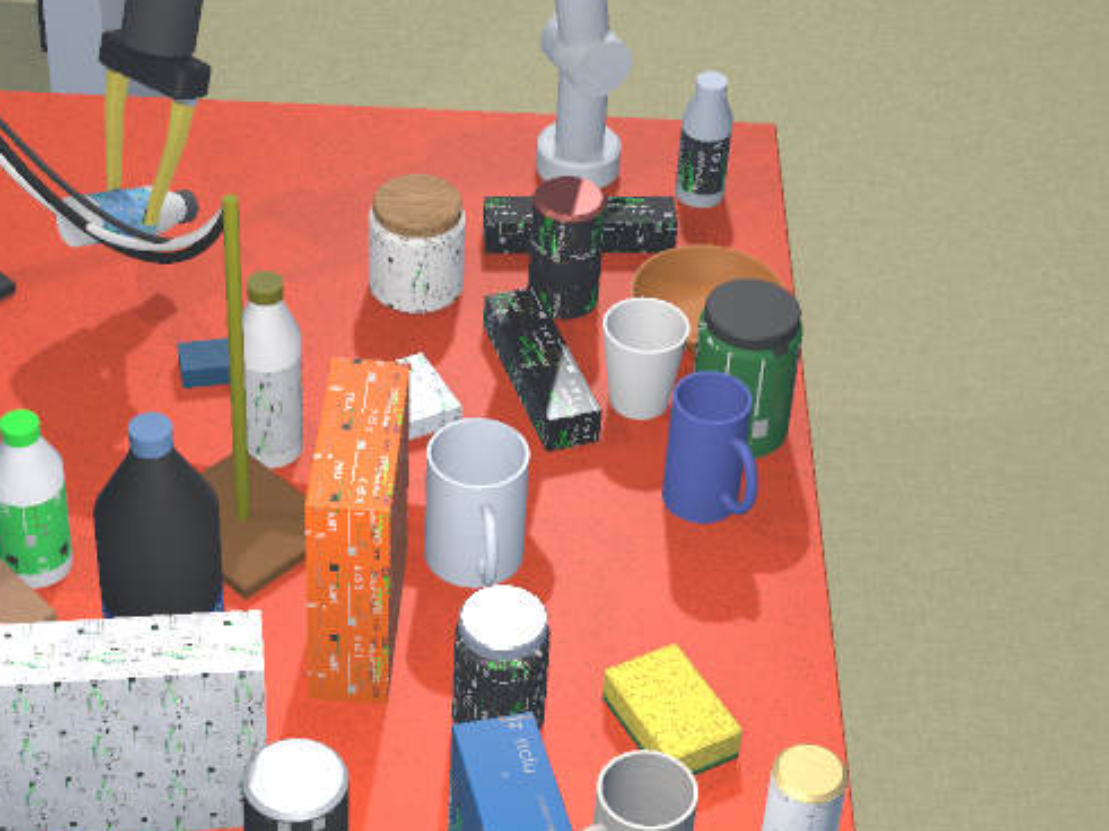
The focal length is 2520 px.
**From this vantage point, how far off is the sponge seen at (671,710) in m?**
1.92 meters

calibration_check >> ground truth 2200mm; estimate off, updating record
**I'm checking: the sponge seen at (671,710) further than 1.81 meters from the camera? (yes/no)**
Yes

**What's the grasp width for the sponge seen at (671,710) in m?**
0.08 meters

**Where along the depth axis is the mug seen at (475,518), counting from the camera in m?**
2.29 meters

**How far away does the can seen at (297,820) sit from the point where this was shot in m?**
1.98 meters

